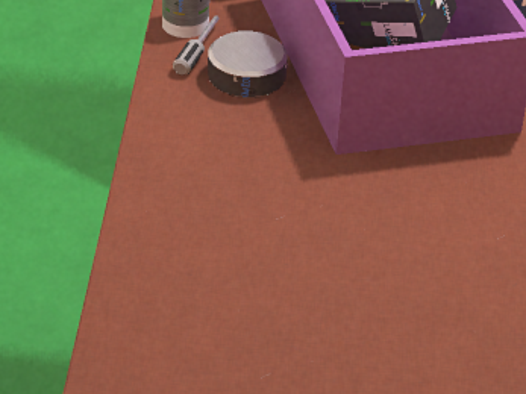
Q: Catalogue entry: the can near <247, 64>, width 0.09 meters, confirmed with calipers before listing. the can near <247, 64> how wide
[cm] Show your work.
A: Actual size = 9.0 cm (from the question)
No estimate is needed, so the answer is 9.0 cm.
